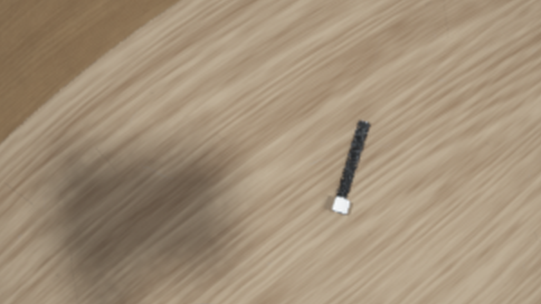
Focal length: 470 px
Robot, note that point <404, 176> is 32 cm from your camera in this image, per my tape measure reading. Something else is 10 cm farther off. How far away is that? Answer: 42 cm.
